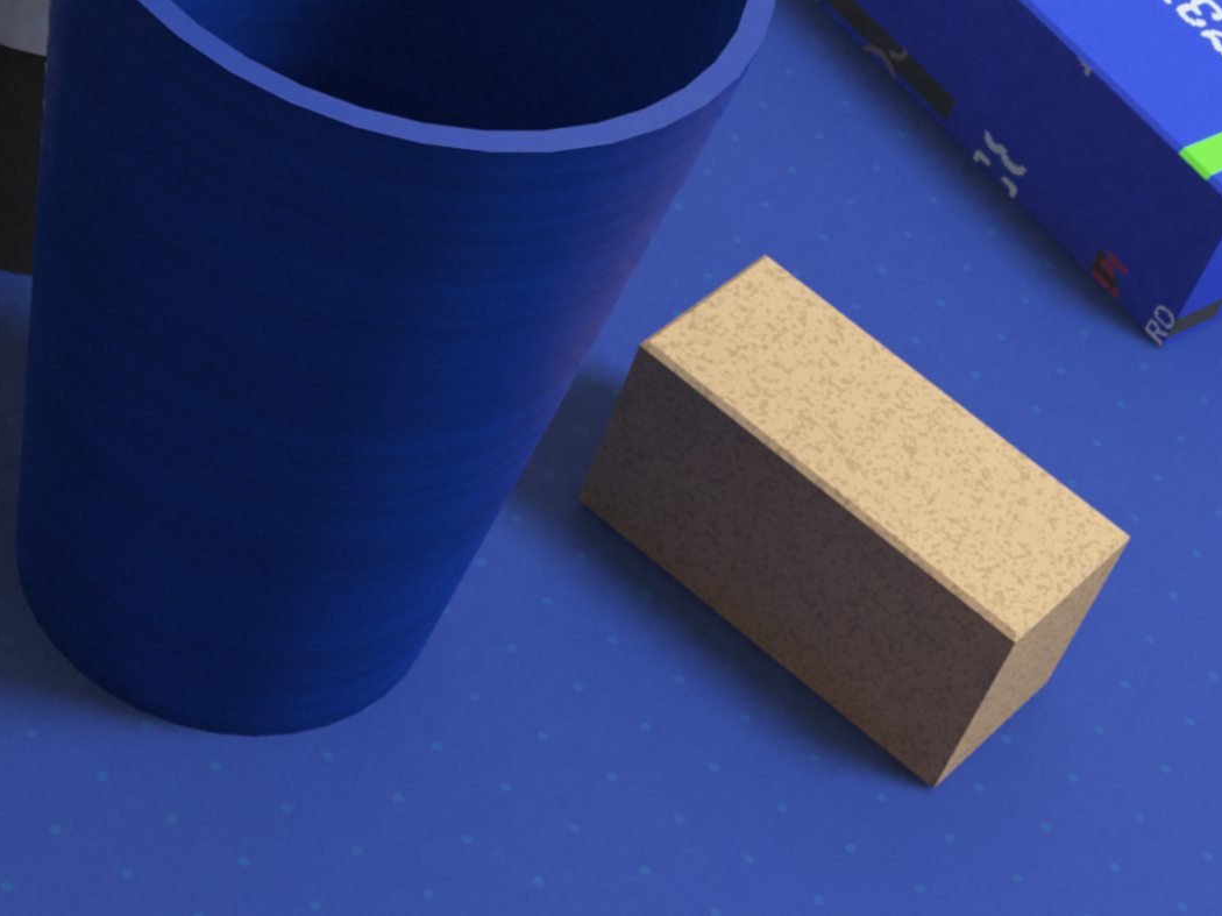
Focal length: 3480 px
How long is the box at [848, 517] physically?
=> My estimate is 3 inches.
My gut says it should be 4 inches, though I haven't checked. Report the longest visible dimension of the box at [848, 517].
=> Around 3 inches long.
